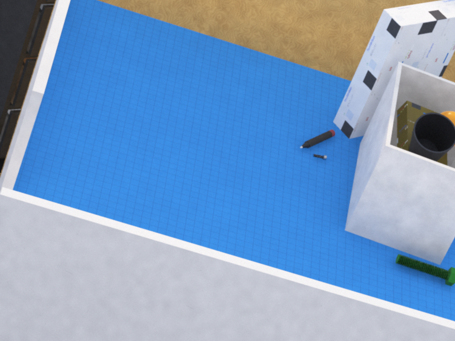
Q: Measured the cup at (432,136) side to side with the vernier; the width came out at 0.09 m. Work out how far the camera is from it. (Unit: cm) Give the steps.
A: True span: about 9.0 cm (from the question)
Opposite edges: (413, 128), (454, 143)
Apparent span = sqrt((454 - 413)^2 + (143 - 128)^2) = 44 px
Focal length: about 1760 px
Depth = focal length * true span / apparent span = 1760 * 9.0 / 44 = 360.0 cm
